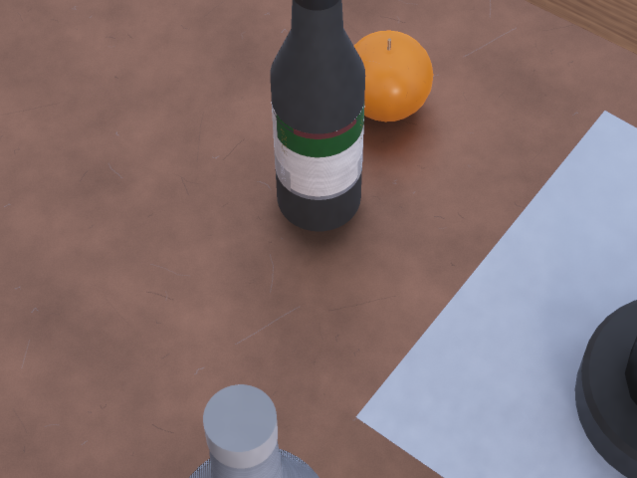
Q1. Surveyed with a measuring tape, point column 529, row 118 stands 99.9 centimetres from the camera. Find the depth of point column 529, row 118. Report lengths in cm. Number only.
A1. 99.9

